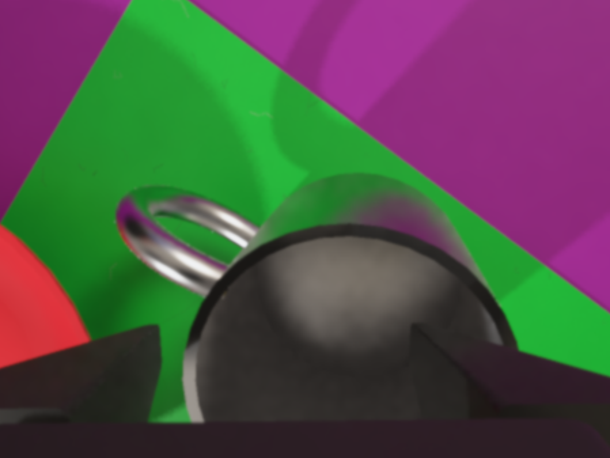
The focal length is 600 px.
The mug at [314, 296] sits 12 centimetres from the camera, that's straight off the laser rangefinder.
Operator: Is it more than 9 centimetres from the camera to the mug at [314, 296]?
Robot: Yes.
